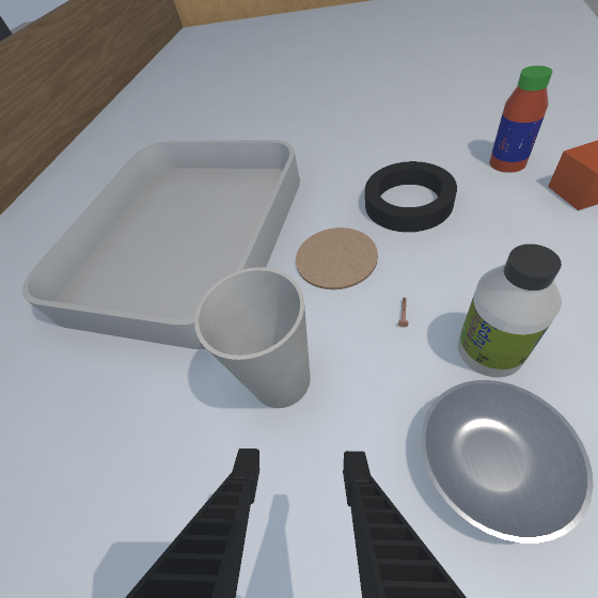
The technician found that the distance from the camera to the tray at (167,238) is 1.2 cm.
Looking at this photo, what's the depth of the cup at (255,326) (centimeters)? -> about 32.1 cm
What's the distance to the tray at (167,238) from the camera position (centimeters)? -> It looks closer to 49.6 cm, so I'd double-check that 1.2 cm.
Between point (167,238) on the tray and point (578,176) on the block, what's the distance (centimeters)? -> about 49.3 cm
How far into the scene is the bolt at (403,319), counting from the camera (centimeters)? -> about 35.2 cm
